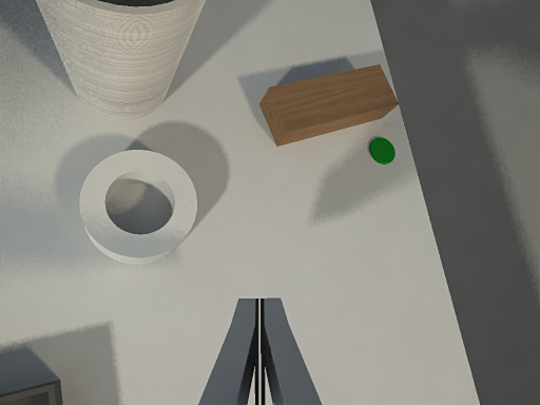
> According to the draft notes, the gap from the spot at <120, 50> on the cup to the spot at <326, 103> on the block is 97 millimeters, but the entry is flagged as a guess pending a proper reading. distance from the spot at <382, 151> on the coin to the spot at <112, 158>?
168 millimeters
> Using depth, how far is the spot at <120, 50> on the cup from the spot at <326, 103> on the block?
128 millimeters
